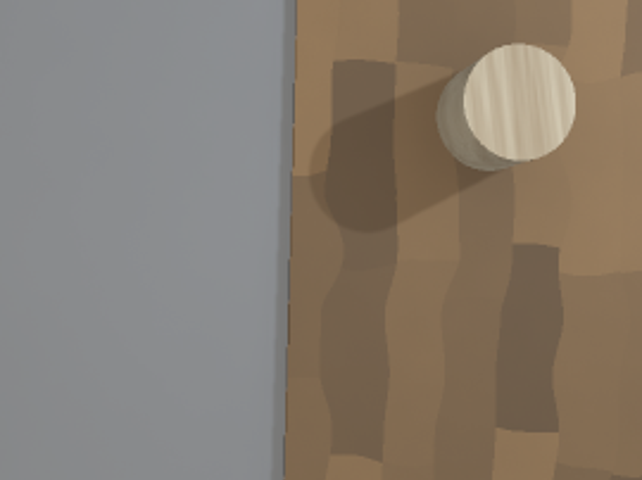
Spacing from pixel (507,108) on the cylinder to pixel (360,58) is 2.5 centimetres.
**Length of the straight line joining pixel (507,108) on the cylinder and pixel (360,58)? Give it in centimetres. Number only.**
2.5

